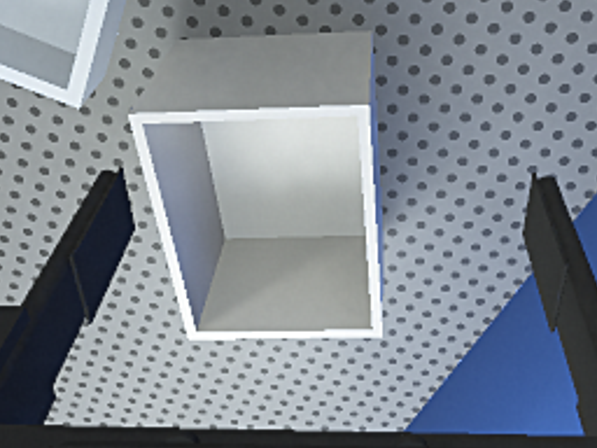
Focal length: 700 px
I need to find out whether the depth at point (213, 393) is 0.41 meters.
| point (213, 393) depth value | 0.543 meters |
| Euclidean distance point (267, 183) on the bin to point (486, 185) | 0.13 meters |
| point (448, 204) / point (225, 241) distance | 0.141 meters |
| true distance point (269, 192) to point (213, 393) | 0.195 meters |
